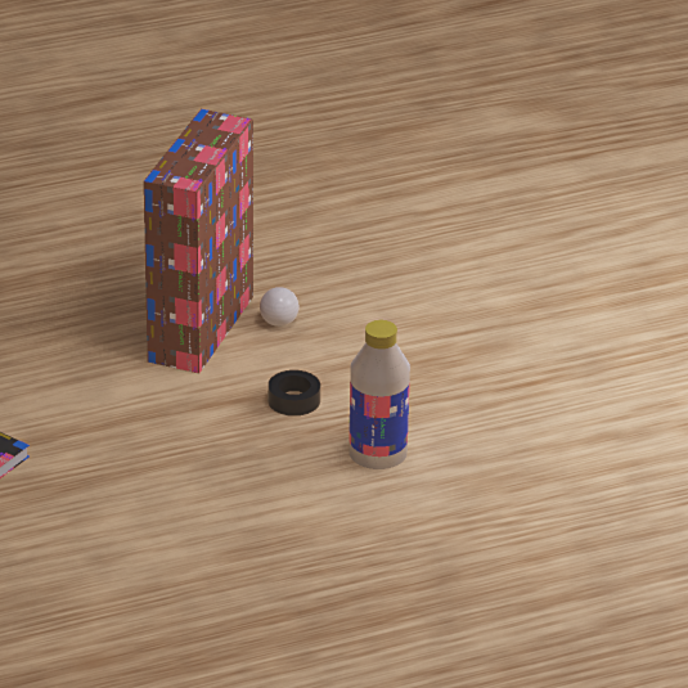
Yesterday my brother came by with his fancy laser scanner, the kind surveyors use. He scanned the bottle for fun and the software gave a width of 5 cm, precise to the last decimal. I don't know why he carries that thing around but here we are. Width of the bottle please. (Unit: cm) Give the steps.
Real size ≈ 5.0 cm (from the question)
So the width is 5.0 cm.
